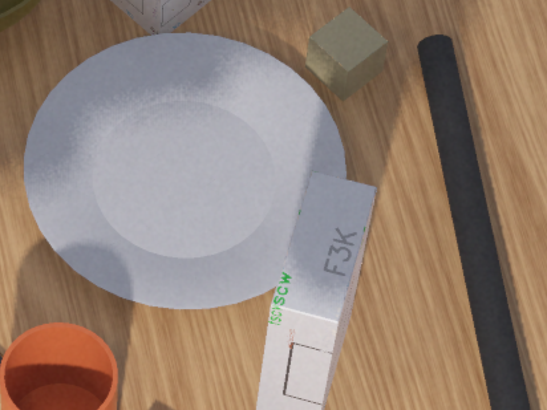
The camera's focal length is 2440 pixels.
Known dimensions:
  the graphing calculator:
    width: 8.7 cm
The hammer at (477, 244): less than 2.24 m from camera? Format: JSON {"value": true}
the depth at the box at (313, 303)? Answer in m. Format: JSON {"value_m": 1.41}
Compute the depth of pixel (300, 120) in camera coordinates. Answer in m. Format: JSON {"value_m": 1.66}
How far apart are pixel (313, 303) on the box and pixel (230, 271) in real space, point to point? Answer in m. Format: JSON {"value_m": 0.19}
